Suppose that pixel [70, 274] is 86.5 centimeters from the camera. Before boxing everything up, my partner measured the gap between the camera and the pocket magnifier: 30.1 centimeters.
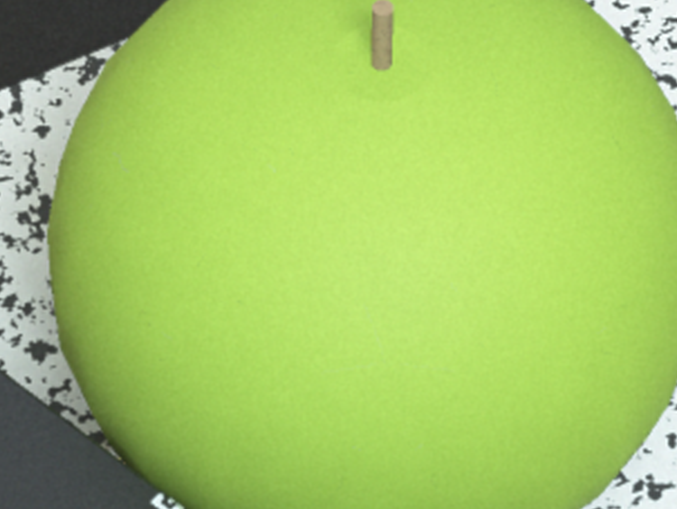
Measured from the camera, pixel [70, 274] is 86.5 centimeters away.
